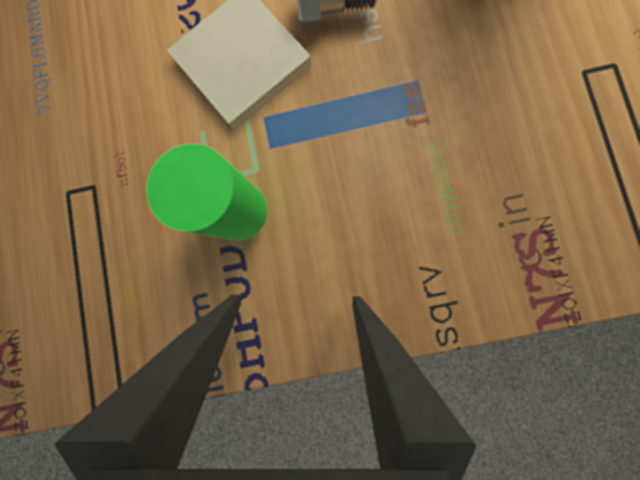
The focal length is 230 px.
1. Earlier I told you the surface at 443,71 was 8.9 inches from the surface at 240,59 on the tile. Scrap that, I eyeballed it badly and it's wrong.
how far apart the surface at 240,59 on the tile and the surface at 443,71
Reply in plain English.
My estimate is 5.7 inches.
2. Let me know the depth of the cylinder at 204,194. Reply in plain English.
Somewhere near 4.3 inches.
